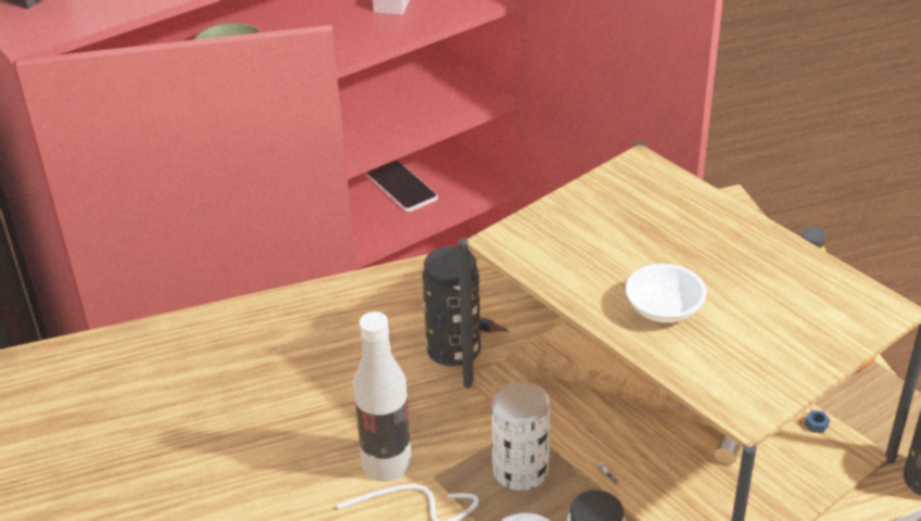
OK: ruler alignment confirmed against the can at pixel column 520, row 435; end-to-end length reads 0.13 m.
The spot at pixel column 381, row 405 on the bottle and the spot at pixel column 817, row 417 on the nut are 0.53 m apart.
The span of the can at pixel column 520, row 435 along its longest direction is 0.13 m.
